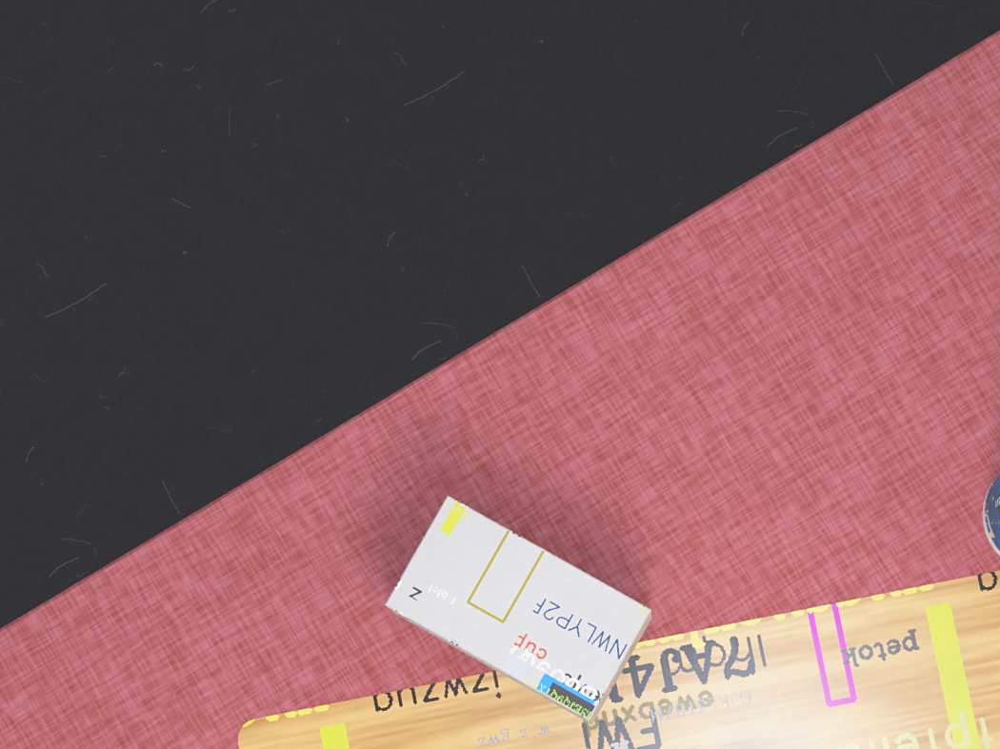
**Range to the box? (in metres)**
around 1.8 meters

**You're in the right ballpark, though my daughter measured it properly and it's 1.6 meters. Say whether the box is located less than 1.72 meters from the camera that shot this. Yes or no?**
yes

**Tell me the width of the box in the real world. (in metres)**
around 0.06 meters

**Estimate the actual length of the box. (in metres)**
around 0.12 meters

